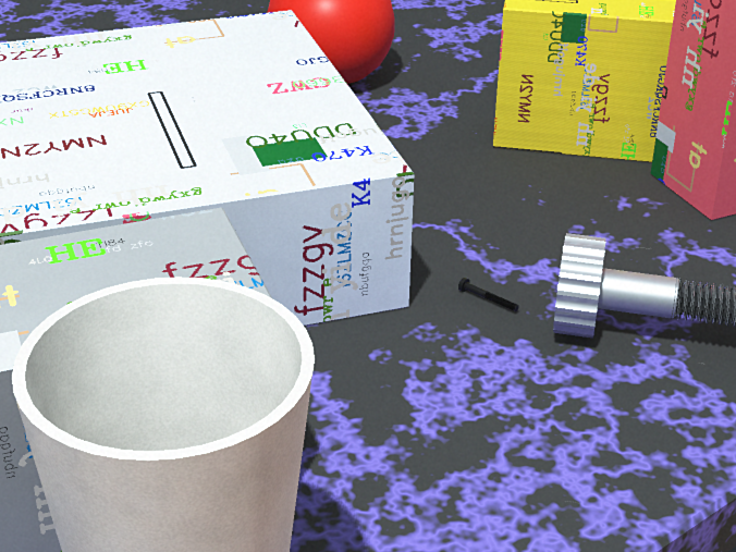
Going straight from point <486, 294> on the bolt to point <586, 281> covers 5 centimetres.
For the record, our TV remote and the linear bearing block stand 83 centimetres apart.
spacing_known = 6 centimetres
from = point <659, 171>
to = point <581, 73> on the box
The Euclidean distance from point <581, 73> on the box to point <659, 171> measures 6 centimetres.
